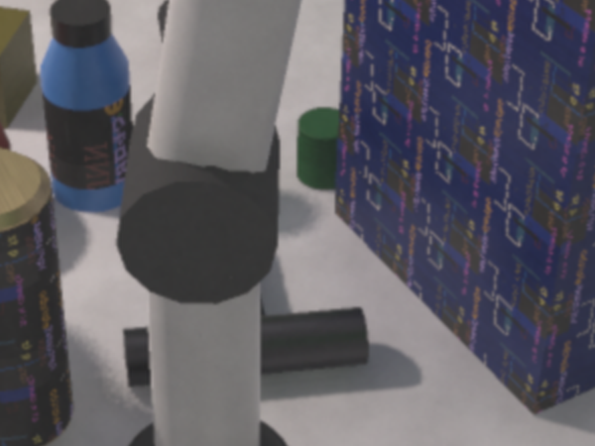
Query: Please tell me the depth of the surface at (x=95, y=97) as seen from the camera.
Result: Approx. 78.7 centimetres
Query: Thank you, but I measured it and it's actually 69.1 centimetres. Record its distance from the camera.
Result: 69.1 centimetres
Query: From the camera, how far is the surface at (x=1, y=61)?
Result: Approx. 75.6 centimetres
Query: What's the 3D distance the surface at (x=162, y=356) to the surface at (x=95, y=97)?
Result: Approx. 20 centimetres
